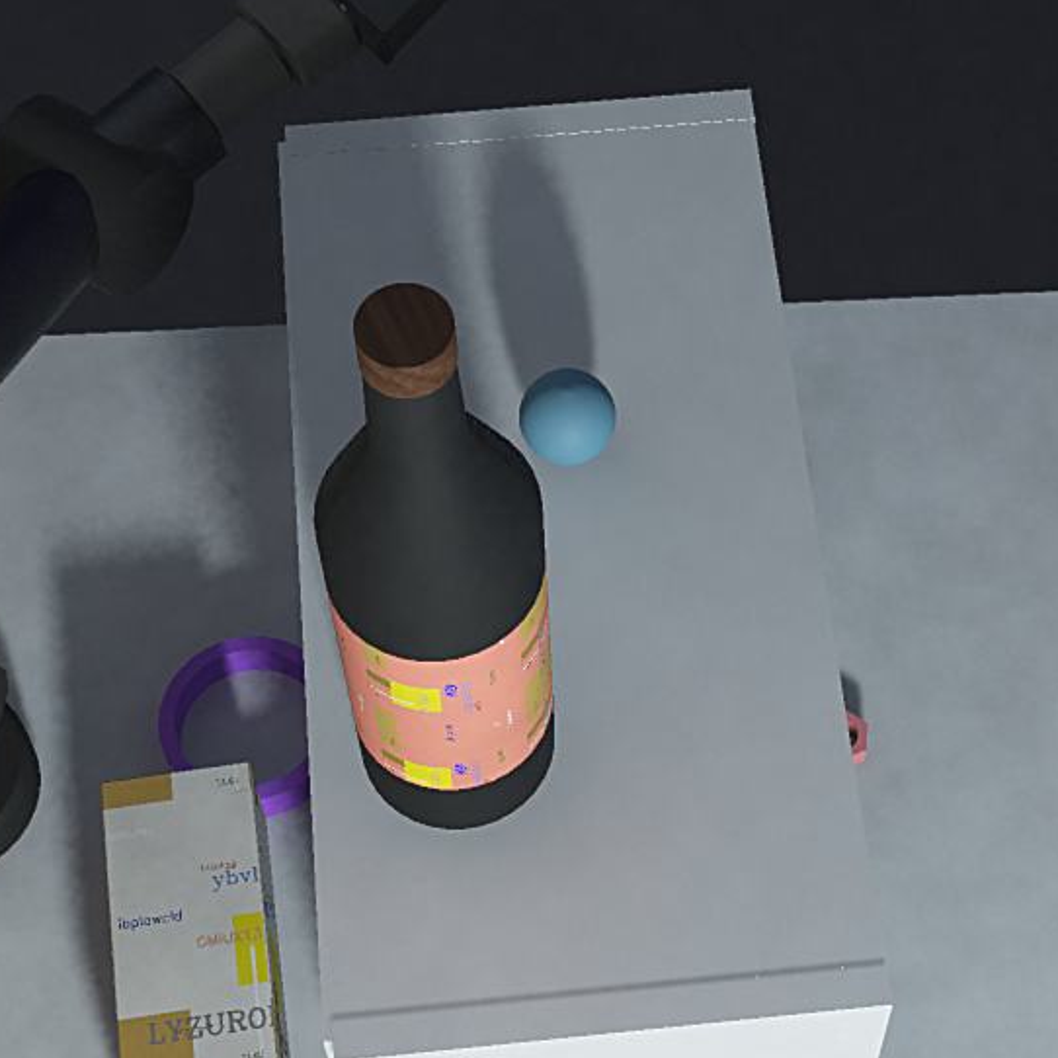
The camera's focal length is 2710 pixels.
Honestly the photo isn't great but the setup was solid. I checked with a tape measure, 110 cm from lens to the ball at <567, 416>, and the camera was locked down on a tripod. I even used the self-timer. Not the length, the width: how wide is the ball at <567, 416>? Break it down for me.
Depth = 110.0 cm (as stated)
Opposite edges: (520, 416), (613, 416)
Size in pixels = 613 − 520 = 93 px
True size = depth × size in pixels / focal length = 110.0 × 93 / 2710 = 3.8 cm
